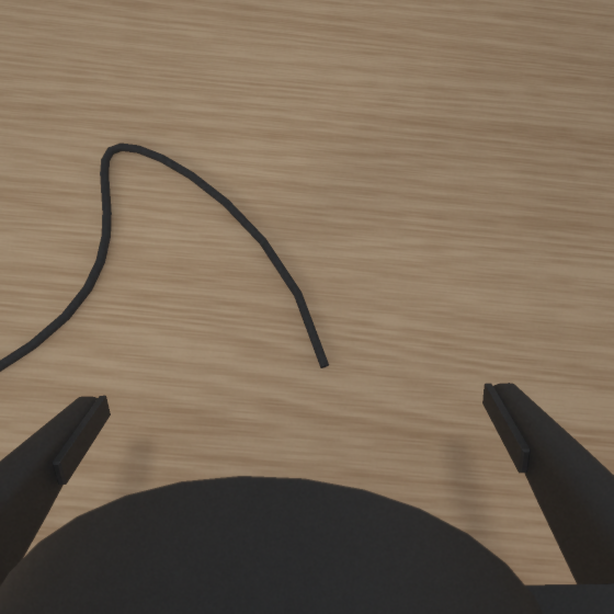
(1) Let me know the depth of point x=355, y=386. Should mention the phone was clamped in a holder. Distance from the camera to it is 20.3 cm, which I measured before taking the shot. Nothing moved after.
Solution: I'll go with the given 20.3 cm.
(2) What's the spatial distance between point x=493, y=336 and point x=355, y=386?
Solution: I get 6.3 cm.
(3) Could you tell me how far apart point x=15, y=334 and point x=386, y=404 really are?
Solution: I get 14.6 cm.
